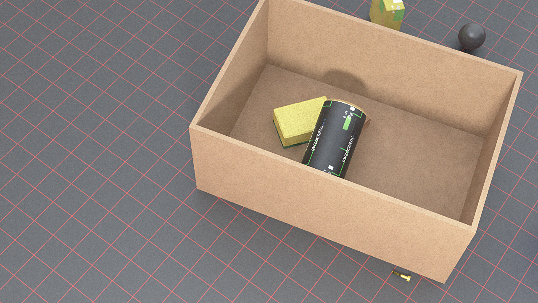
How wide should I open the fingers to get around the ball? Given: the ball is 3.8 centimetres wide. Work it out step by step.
Physical span = 3.8 cm, as given
Answer: 3.8 cm
